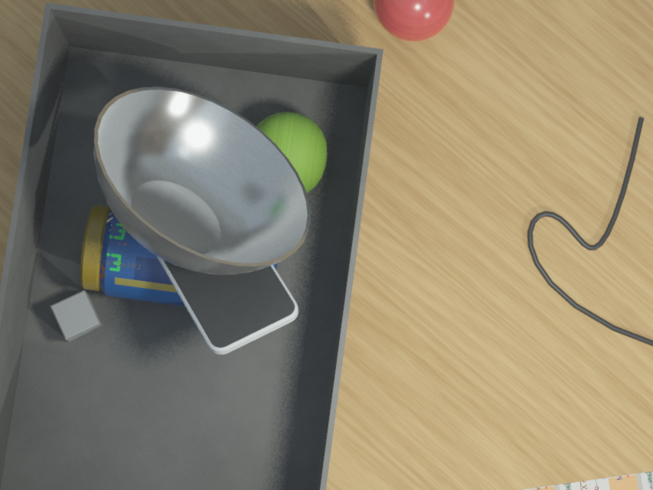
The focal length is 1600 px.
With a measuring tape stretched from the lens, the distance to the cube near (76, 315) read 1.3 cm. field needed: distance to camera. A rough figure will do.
1.3 cm can't be right. It looks like about 1.28 m.
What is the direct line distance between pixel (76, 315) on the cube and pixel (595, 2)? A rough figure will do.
0.51 m
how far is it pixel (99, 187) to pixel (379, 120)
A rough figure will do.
0.24 m
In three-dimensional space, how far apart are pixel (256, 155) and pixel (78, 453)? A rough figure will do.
0.28 m
